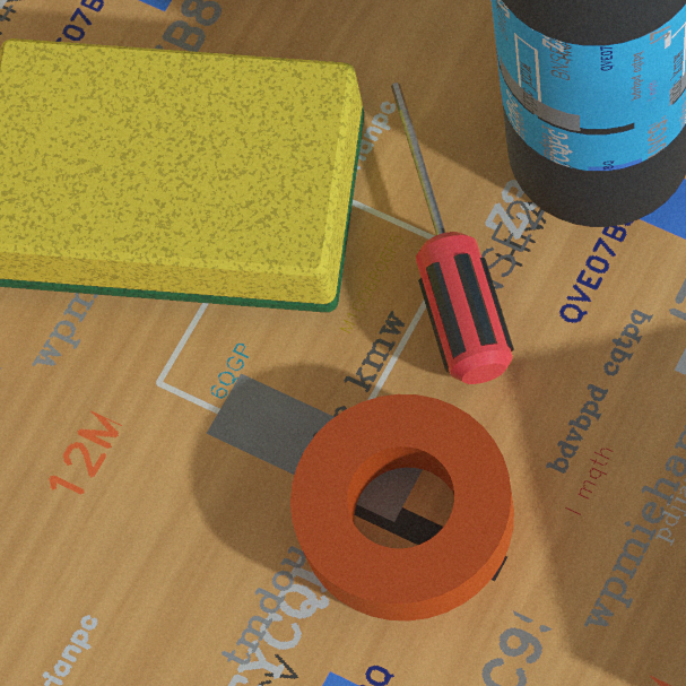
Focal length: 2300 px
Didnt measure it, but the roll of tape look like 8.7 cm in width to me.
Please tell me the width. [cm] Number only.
6.5

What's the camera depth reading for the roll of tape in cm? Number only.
68.7

